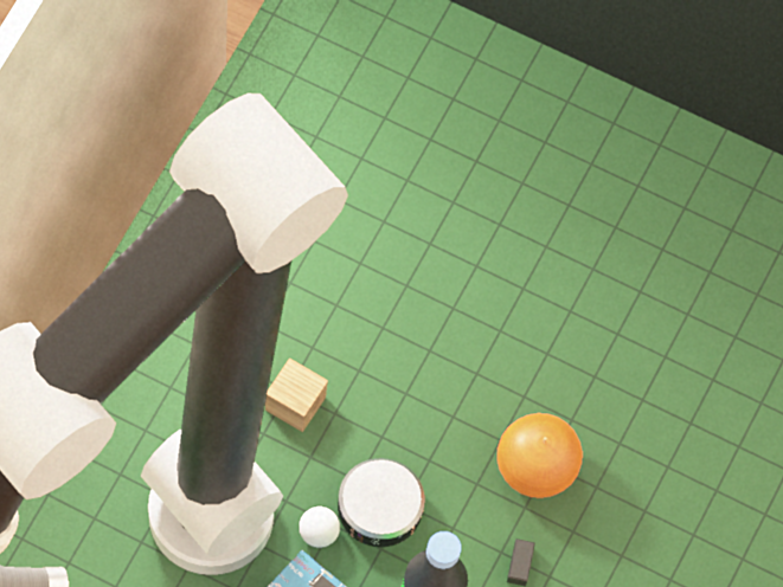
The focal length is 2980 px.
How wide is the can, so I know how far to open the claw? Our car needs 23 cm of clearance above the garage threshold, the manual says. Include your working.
Depth ≈ 294.7 cm
Endpoints: (338, 502), (423, 502)
Apparent size = 423 - 338 = 85 px
True size = depth * apparent size / focal length = 294.7 * 85 / 2980 = 8.4 cm
